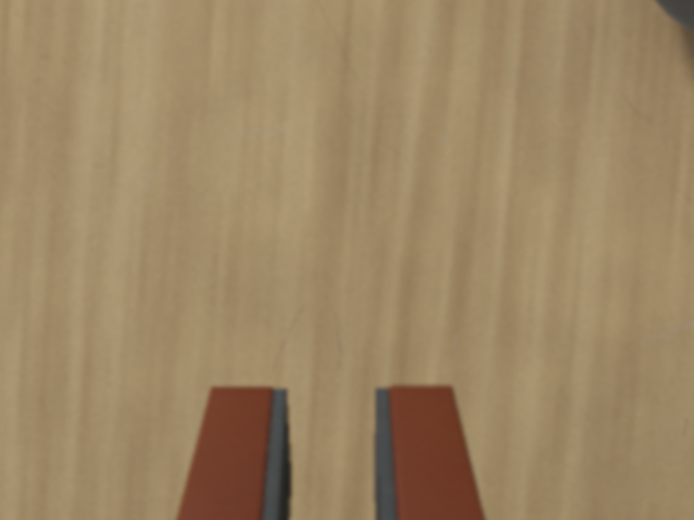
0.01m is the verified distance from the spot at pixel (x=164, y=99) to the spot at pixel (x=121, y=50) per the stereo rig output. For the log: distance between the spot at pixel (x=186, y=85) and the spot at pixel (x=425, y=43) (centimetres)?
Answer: 3.8 cm
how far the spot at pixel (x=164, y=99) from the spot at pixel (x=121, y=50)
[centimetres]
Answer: 1 cm
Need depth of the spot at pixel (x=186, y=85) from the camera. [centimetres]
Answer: 13.7 cm
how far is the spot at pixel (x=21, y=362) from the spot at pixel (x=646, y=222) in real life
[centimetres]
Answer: 10 cm
